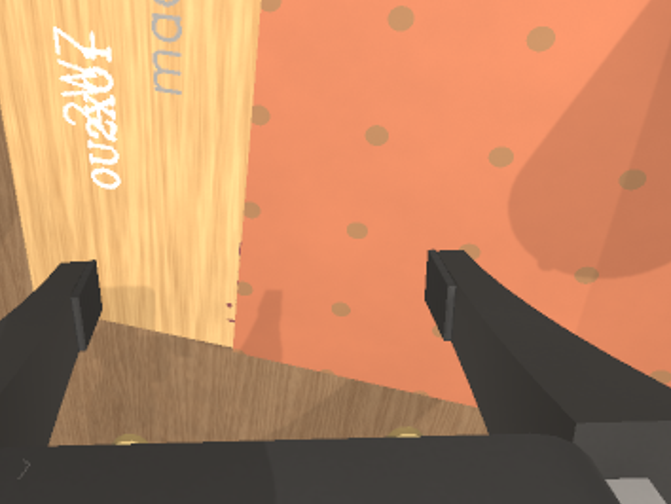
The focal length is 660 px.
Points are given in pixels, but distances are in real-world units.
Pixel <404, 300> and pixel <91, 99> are 194 millimeters apart.
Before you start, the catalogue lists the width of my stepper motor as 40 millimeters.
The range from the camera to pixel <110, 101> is 312 millimeters.
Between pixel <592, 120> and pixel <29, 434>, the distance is 257 millimeters.
